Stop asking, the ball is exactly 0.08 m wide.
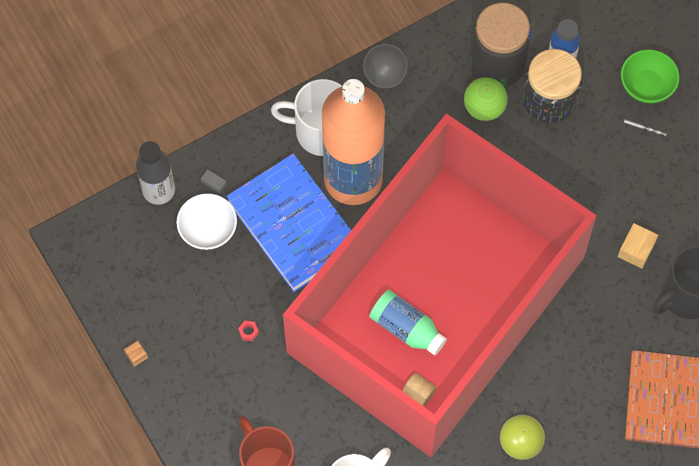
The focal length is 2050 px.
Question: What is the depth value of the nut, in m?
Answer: 3.66

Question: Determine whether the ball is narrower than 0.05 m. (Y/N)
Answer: N

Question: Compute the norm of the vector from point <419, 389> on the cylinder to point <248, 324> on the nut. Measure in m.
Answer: 0.33

